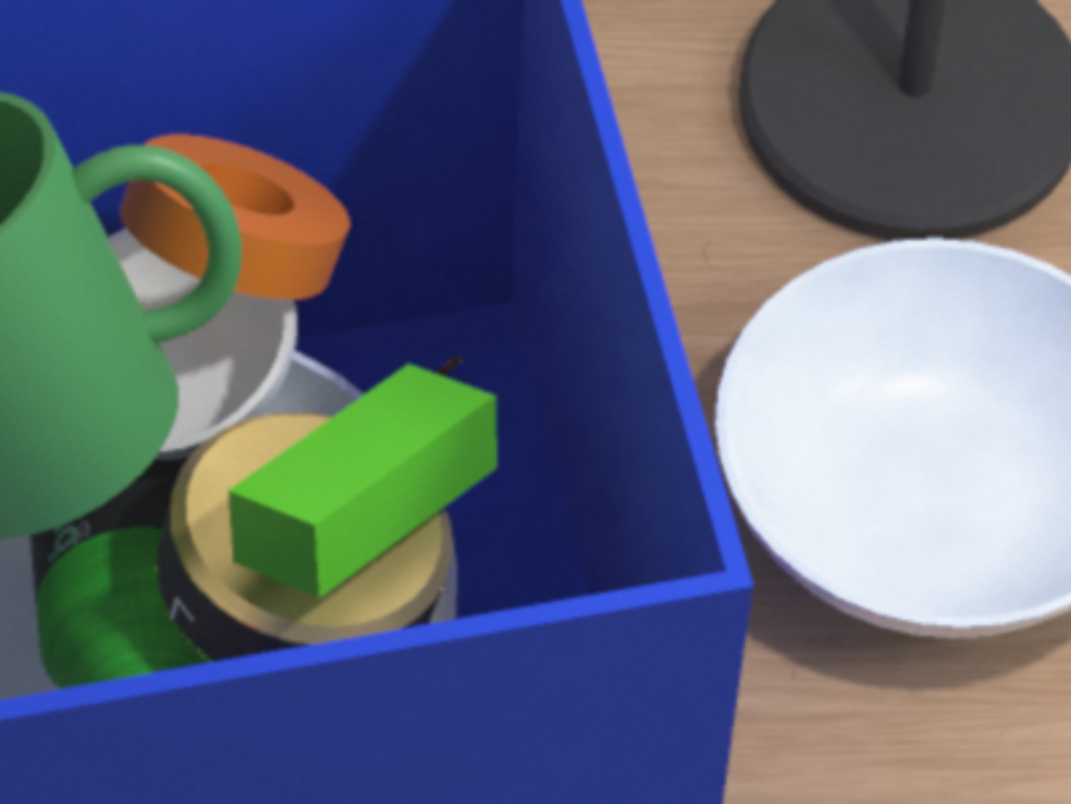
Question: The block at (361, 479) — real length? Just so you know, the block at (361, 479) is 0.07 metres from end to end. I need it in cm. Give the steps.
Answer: Physical size ~ 7.0 cm (your figure)
No estimate is needed, so the answer is 7.0 cm.
